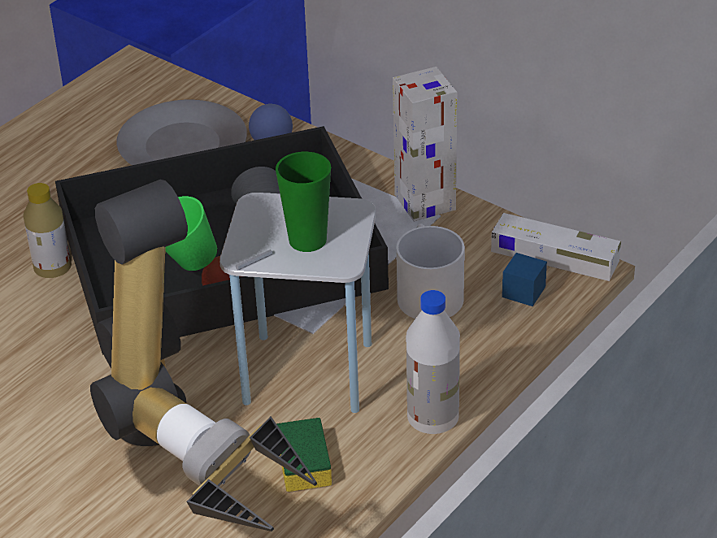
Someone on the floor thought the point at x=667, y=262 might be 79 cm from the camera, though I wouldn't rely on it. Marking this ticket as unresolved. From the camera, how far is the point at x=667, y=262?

Estimated at 368 cm.

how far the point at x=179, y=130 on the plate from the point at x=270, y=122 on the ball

About 17 cm, straight-line.

